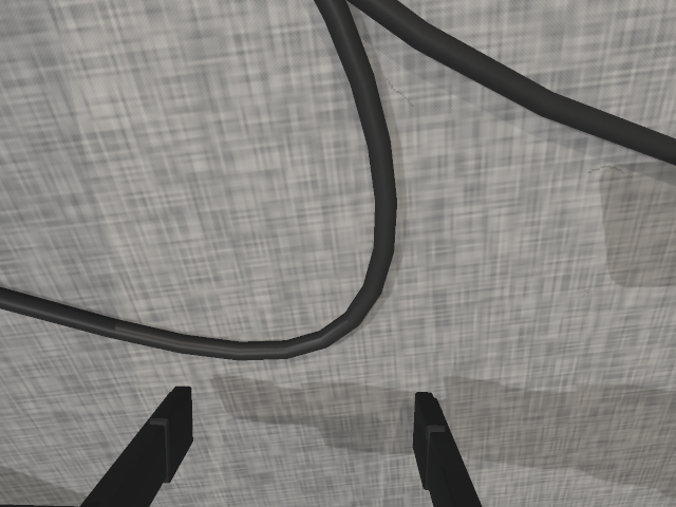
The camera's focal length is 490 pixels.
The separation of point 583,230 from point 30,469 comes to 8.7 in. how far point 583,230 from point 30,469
8.7 in
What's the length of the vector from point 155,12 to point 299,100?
1.5 in
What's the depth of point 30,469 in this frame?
7.6 in
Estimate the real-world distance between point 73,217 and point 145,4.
2.4 in
